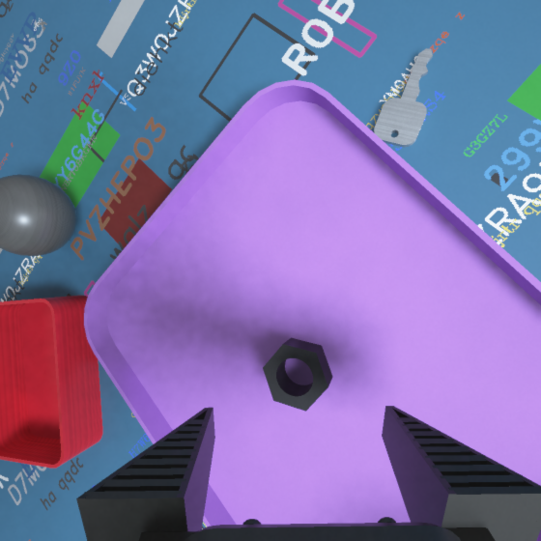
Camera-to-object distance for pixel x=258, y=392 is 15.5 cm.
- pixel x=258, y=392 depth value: 15.5 cm
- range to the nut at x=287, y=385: 14.2 cm
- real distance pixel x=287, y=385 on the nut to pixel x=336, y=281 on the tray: 5.3 cm
